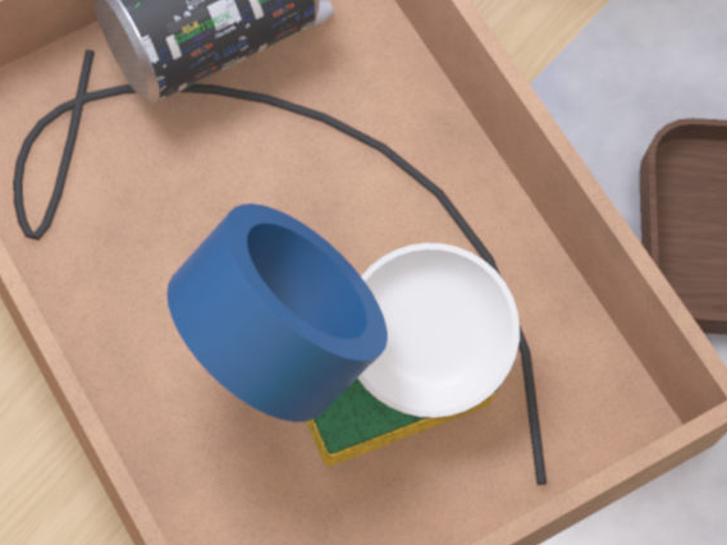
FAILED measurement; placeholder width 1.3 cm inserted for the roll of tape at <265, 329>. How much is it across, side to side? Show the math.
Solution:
Depth ≈ 85.4 cm
Opposite edges: (204, 242), (347, 385)
Size in pixels = √((347 − 204)² + (385 − 242)²) = 202 px
Focal length ≈ 1760 px
Actual size = depth × size in pixels / focal length = 85.4 × 202 / 1760 = 9.8 cm
